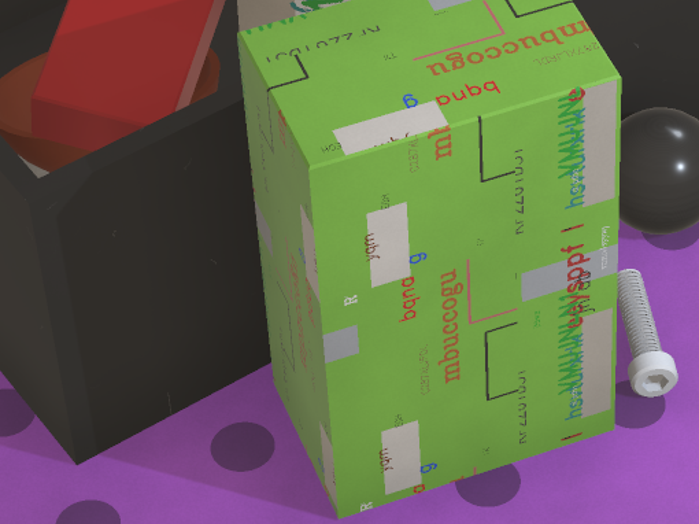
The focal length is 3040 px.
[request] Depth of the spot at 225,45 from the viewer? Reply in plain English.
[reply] Depth: 111 centimeters.
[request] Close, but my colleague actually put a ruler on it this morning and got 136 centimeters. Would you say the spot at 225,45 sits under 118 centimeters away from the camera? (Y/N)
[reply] N.
